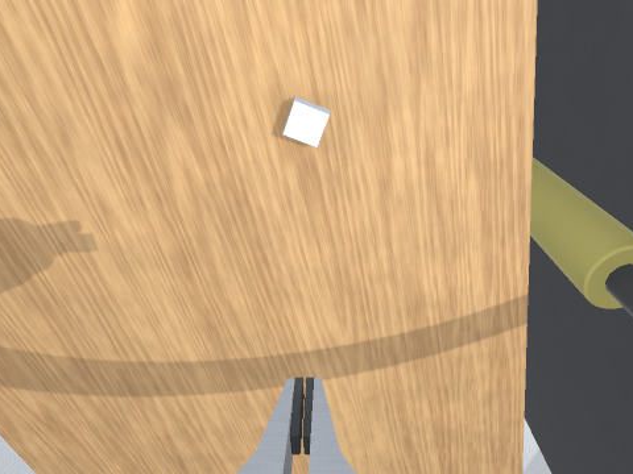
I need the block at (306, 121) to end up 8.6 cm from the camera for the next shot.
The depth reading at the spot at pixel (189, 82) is 39 cm.
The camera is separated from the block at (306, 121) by 38.7 cm.
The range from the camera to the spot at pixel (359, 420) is 62.3 cm.
